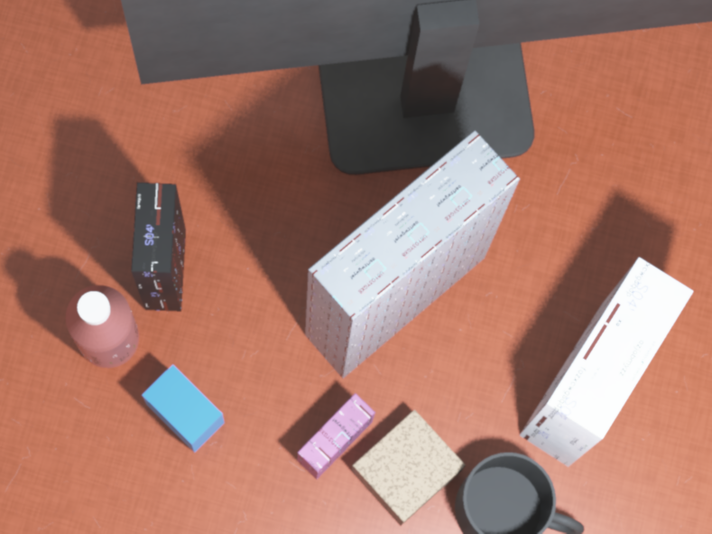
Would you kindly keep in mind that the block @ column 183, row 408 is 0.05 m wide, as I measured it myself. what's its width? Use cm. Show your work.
Real size ≈ 5.0 cm (from the question)
So the width is 5.0 cm.
